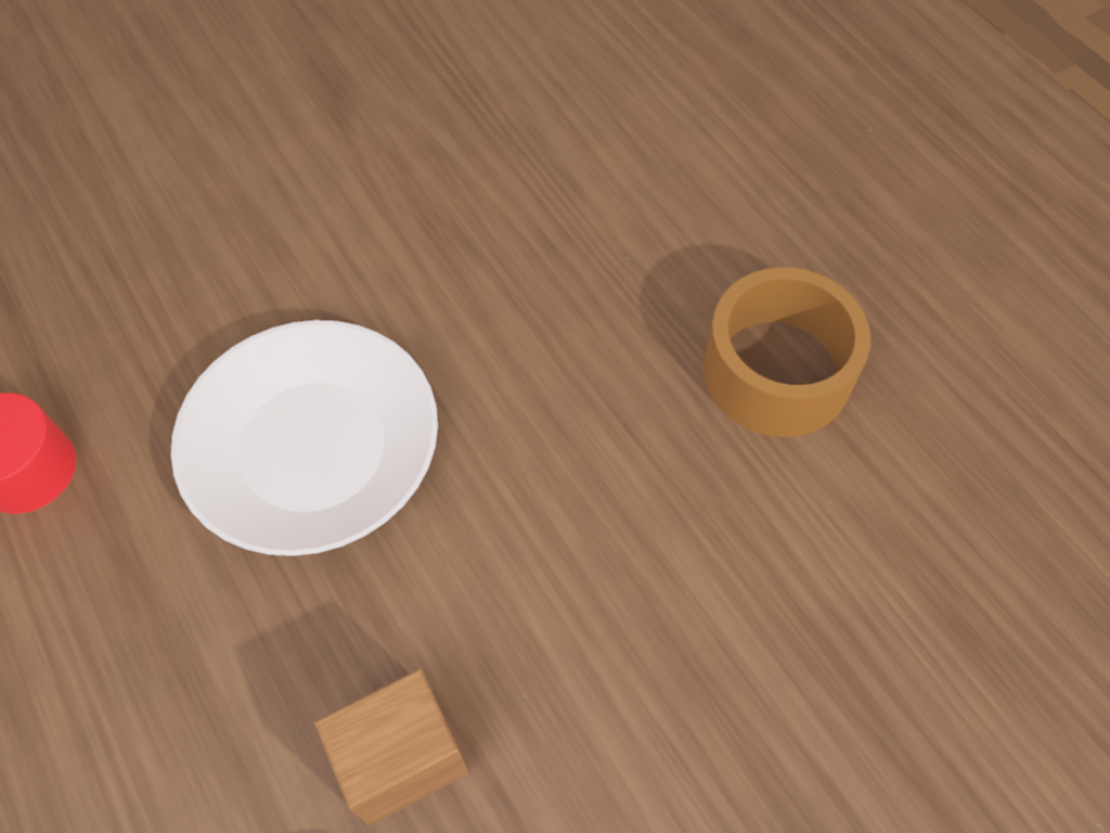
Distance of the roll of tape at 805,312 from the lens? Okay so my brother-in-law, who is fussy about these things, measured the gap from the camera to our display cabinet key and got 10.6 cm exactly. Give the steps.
Actual size ≈ 9.1 cm
Edge pixels: (715, 317), (853, 386)
Size in the image = √((853 - 715)² + (386 - 317)²) = 154 px
Focal length ≈ 1040 px
Depth = focal length × actual size / size in the image = 1040 × 9.1 / 154 = 61.5 cm
